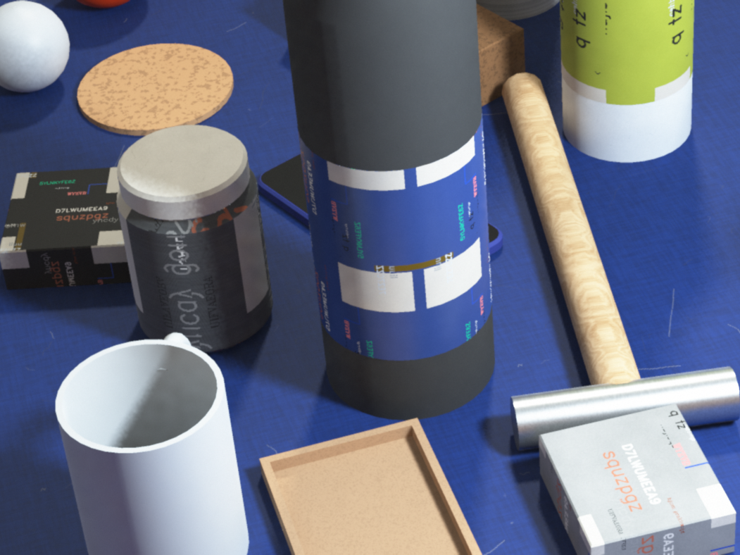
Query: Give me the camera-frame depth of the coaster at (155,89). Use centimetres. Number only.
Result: 131.3
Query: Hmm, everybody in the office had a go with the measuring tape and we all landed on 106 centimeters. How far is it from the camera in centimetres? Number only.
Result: 106
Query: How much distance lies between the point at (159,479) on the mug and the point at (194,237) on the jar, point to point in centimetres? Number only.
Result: 14
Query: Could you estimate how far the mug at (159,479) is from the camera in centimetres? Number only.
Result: 74.8
